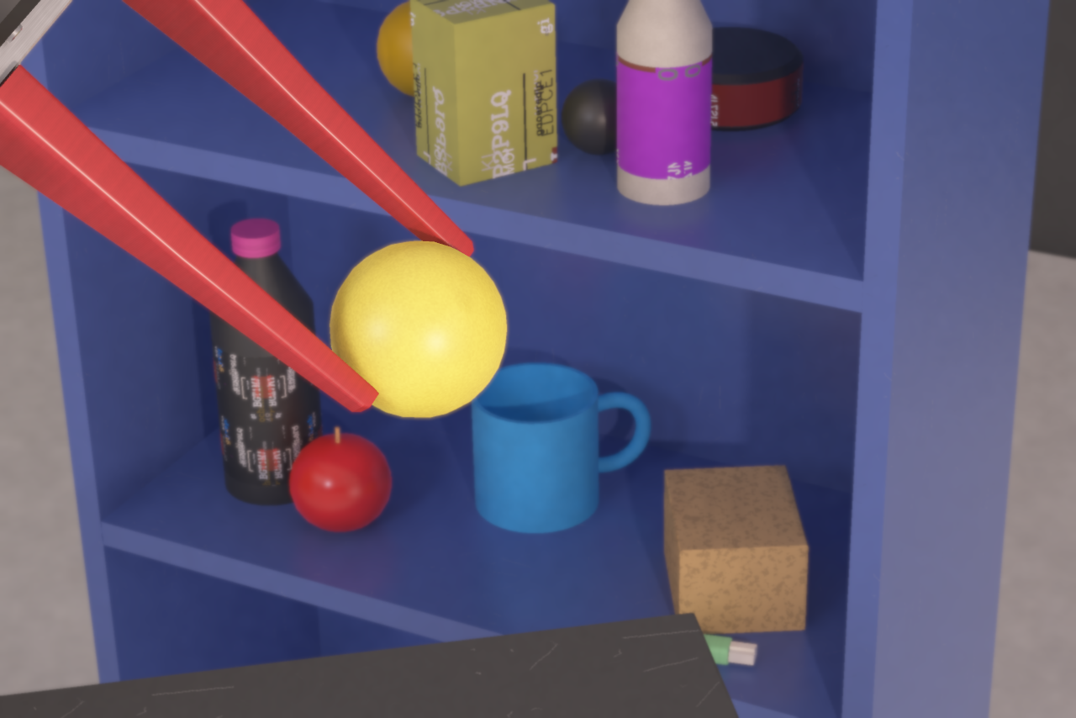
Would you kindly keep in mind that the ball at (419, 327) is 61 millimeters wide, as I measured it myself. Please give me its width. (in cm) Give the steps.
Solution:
Actual span ≈ 6.1 cm (as stated)
No estimate is needed, so the answer is 6.1 cm.
